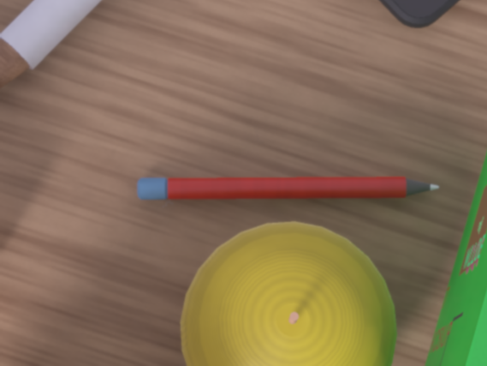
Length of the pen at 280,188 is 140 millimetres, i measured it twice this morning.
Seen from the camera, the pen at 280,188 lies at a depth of 608 millimetres.
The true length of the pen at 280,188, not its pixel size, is 140 millimetres.
